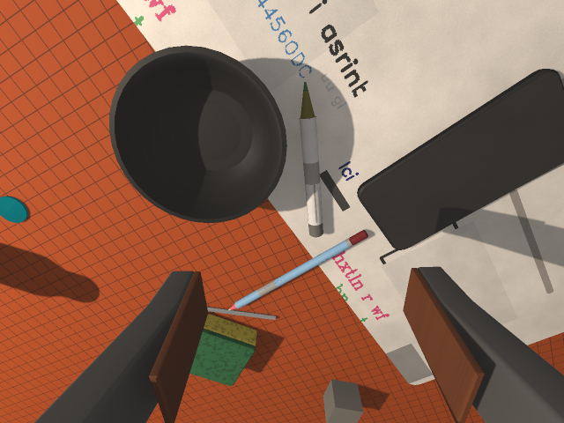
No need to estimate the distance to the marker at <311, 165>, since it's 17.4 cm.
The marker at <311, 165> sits 17.4 cm from the camera.
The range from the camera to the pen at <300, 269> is 21.2 cm.
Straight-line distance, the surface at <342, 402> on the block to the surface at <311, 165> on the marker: 21.1 cm.
